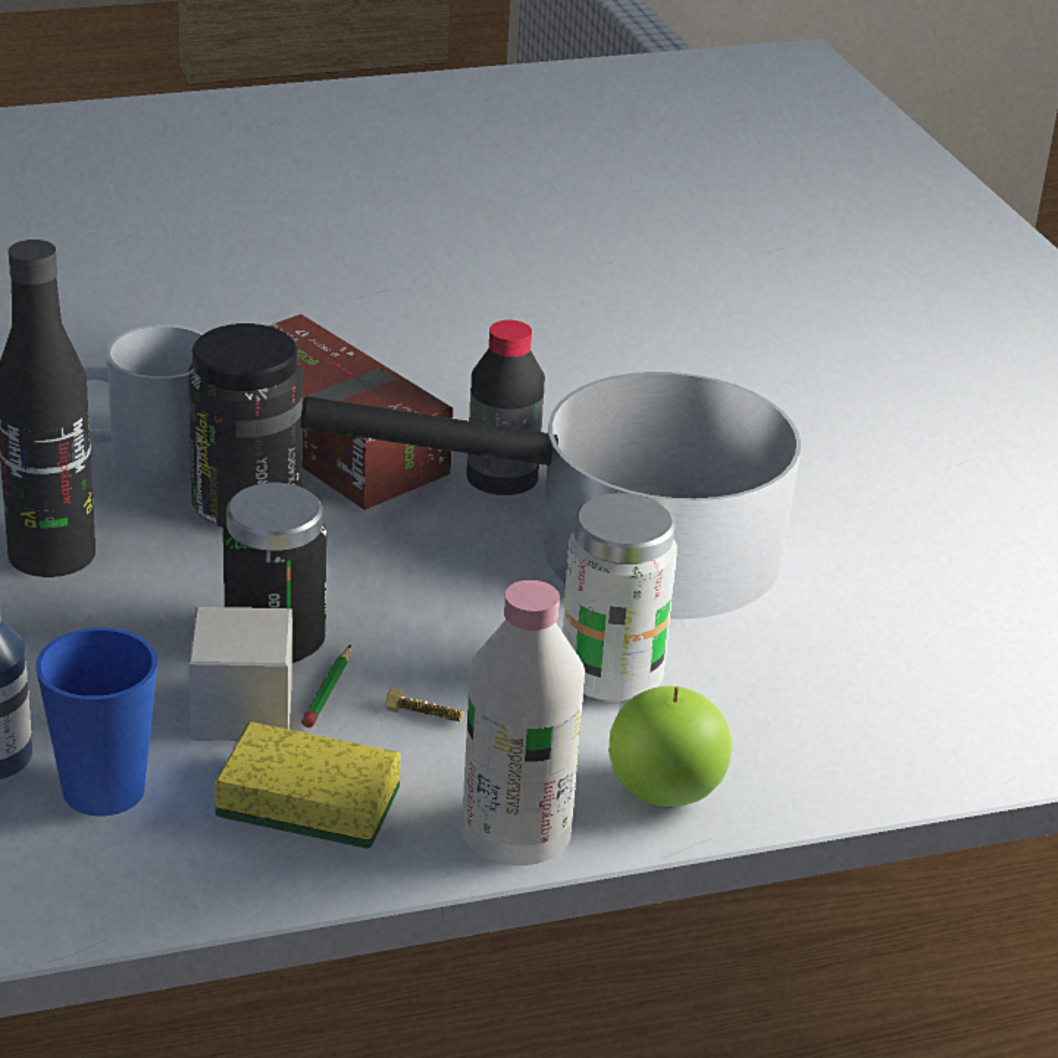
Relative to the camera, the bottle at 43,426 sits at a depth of 155 cm.
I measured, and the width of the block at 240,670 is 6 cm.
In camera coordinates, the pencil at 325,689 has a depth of 145 cm.
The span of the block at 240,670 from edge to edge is 6 cm.
